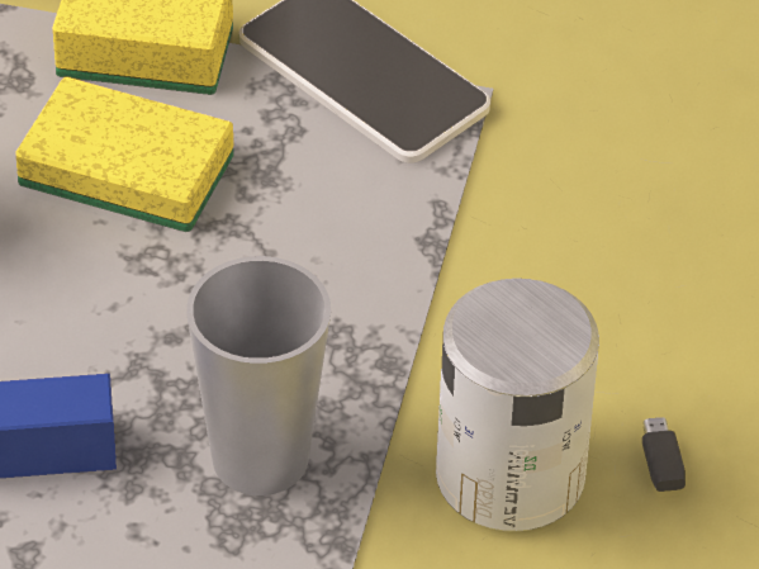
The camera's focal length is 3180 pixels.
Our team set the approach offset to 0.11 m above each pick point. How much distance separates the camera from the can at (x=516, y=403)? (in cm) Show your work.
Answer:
Physical span ≈ 7.2 cm
Edge pixels: (440, 401), (592, 409)
Span in pixels = sqrt((592 - 440)^2 + (409 - 401)^2) = 152 px
Depth = focal length * physical span / span in pixels = 3180 * 7.2 / 152 = 150.6 cm
